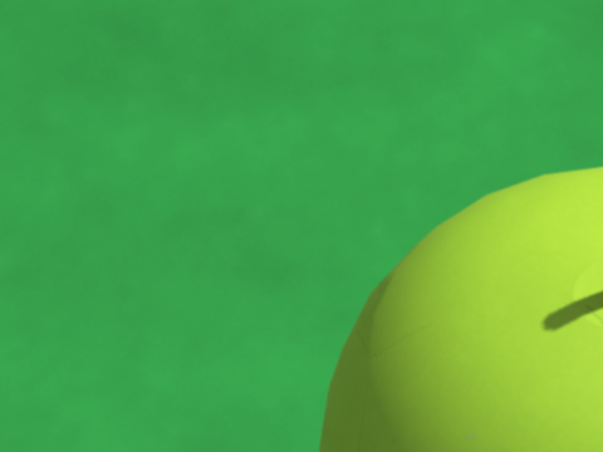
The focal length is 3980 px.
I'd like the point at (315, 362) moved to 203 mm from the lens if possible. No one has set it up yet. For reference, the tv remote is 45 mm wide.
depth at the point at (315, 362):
1456 mm
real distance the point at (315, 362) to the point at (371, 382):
961 mm
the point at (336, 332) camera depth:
1464 mm
